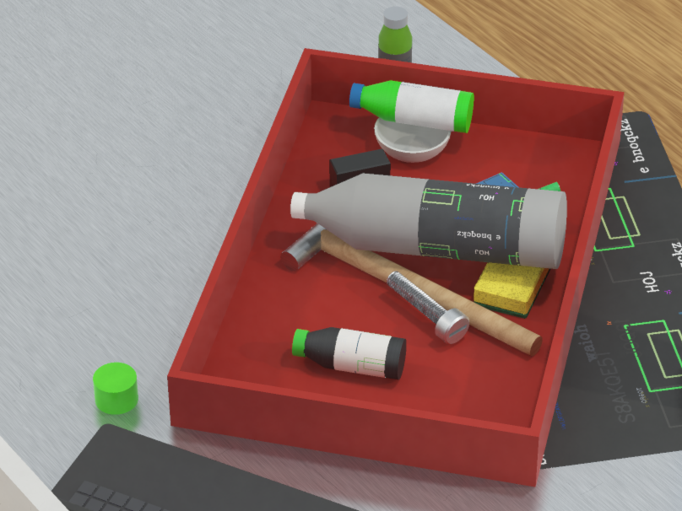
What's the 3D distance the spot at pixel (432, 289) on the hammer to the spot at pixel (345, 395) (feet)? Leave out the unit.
0.6
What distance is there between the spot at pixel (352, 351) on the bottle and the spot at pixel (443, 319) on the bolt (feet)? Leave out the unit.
0.4
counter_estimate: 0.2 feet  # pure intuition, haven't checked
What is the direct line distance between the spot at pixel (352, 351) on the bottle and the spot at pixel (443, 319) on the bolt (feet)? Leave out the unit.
0.4
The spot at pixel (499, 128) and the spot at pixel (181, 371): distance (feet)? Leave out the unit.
2.1
